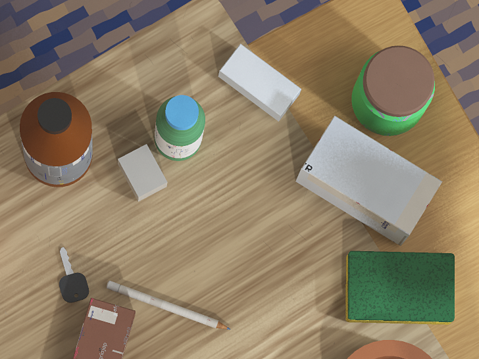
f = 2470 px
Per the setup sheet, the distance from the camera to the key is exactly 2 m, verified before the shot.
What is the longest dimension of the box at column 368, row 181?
0.1 m end to end.
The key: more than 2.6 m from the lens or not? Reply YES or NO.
NO
